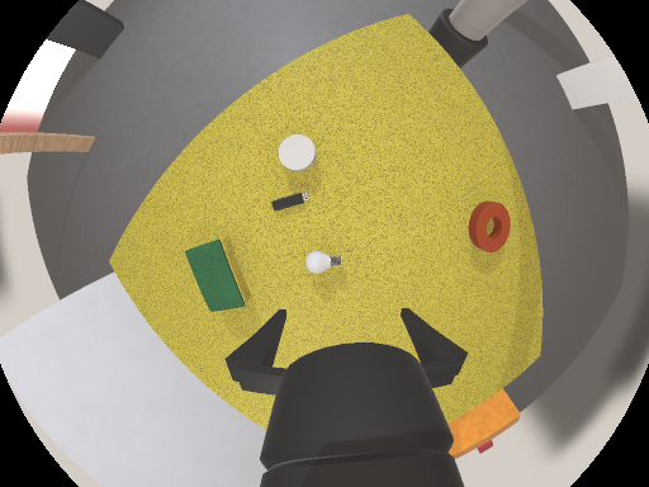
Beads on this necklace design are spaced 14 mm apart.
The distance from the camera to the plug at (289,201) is 250 mm.
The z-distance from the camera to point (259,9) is 754 mm.
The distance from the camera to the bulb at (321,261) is 246 mm.
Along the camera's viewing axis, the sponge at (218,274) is 249 mm out.
